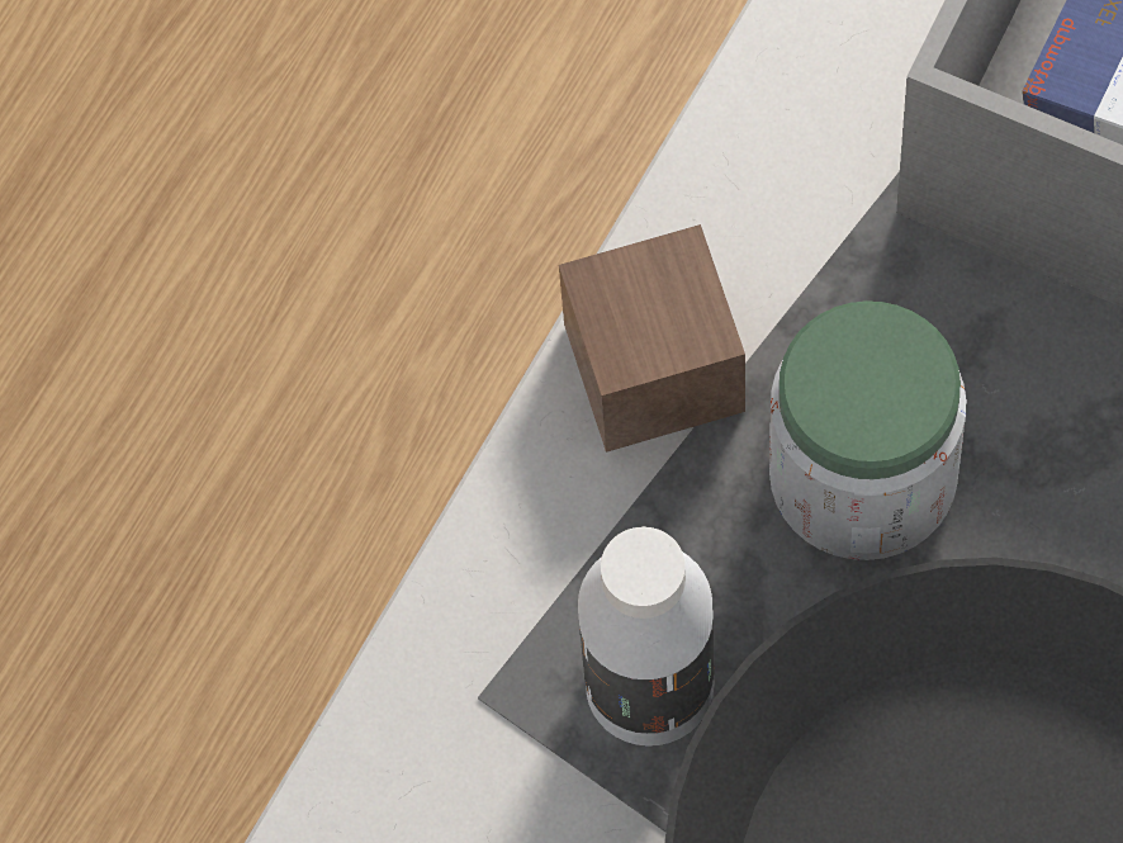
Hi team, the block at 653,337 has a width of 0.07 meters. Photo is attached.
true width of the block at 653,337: 0.07 meters
